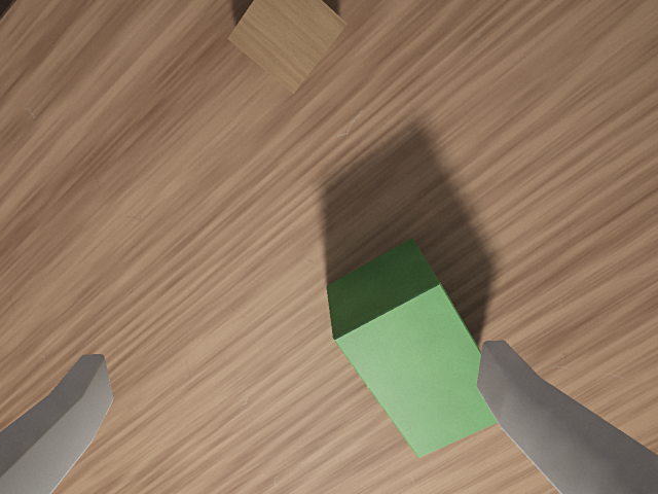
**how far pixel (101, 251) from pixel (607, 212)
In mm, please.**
323 mm.

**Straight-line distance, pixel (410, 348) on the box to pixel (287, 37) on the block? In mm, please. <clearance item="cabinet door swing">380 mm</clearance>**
172 mm.

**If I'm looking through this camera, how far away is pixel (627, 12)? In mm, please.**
269 mm.

